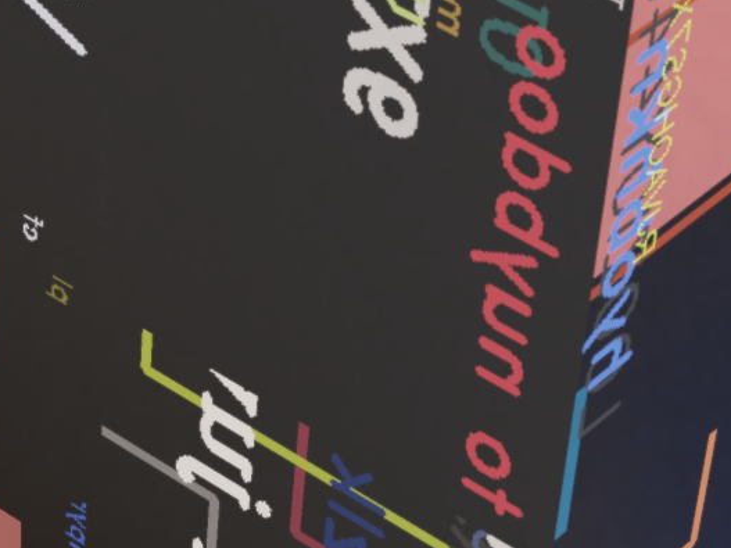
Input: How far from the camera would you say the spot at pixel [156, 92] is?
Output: 430 mm
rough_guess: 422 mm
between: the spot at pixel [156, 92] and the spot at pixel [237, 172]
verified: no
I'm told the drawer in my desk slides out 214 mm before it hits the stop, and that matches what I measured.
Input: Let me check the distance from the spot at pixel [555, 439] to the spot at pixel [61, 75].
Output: 78 mm
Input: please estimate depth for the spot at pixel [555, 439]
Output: 412 mm
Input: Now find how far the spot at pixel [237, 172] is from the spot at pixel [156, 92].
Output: 14 mm
